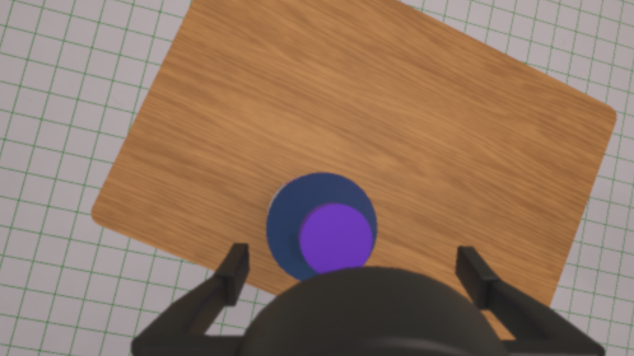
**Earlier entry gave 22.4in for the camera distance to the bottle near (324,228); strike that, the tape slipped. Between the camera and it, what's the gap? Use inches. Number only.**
6.3

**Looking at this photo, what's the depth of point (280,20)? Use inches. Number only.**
12.2

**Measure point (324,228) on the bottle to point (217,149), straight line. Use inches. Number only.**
6.7

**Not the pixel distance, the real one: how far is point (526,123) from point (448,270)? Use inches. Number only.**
5.7

